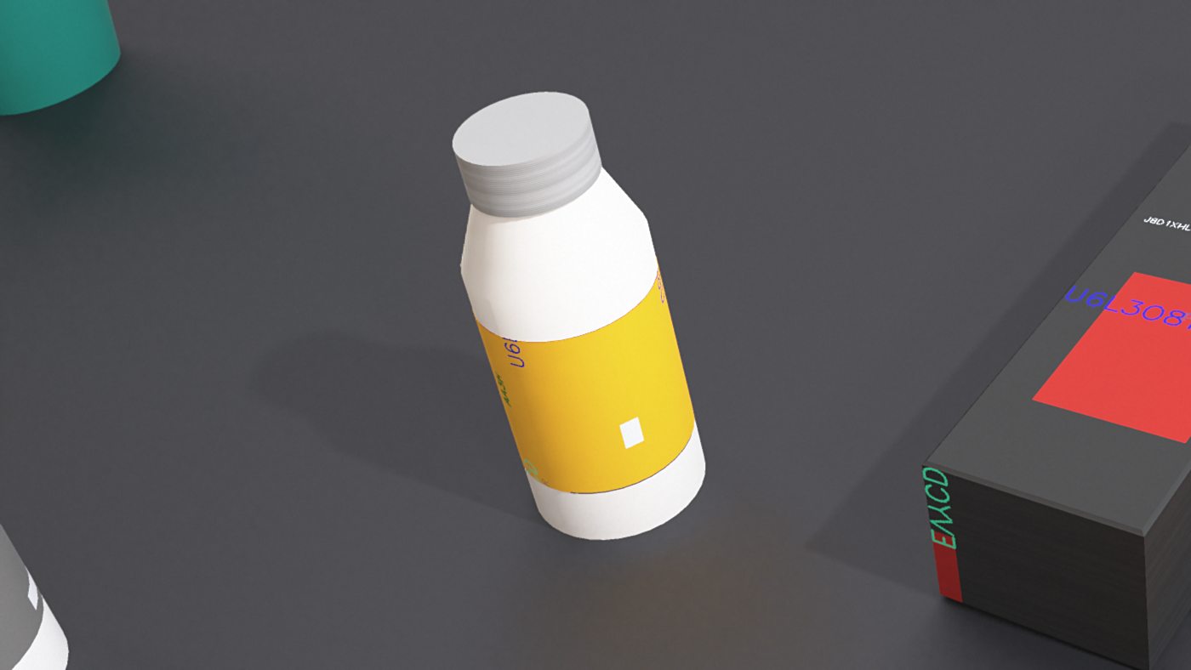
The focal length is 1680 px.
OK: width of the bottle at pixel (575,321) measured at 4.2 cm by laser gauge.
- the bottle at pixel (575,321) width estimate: 4.2 cm.
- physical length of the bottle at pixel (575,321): 10.8 cm.
